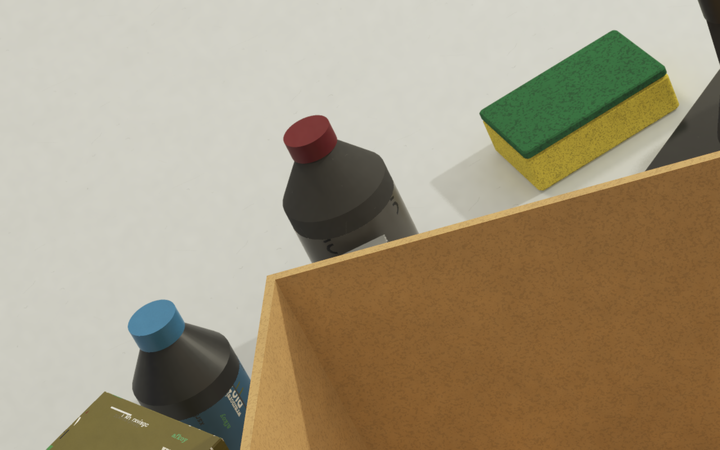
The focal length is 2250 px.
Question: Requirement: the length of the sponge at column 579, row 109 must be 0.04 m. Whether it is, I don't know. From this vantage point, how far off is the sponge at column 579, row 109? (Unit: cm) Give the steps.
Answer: True size ≈ 11.9 cm
Endpoints: (502, 156), (657, 61)
Size in pixels = sqrt((657 - 502)^2 + (156 - 61)^2) = 182 px
Depth = focal length * true size / size in pixels = 2250 * 11.9 / 182 = 147.1 cm
